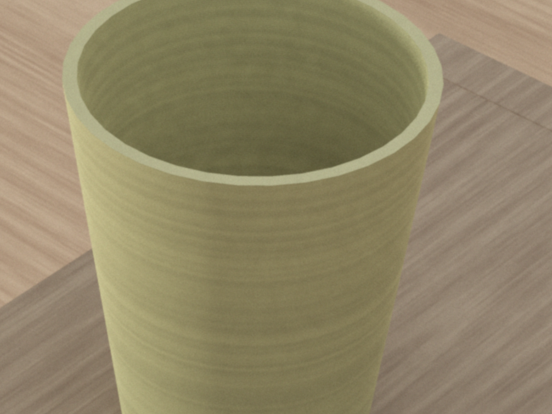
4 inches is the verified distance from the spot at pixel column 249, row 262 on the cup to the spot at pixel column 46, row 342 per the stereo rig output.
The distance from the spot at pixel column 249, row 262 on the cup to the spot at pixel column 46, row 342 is 4 inches.
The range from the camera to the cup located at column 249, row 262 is 22 inches.
